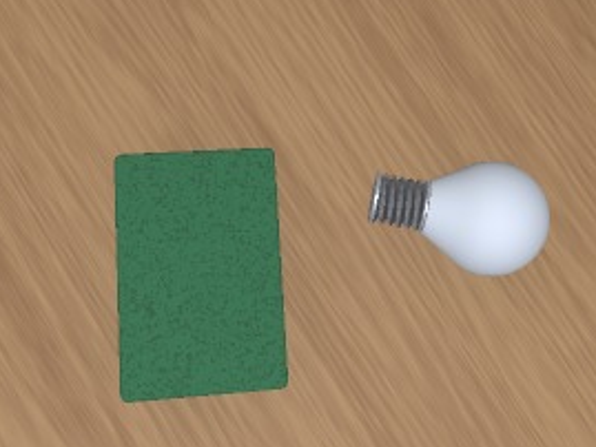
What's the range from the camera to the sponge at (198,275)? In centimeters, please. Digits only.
39.2
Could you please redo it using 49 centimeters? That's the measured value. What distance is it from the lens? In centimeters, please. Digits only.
49
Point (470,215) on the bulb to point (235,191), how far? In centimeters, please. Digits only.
13.9
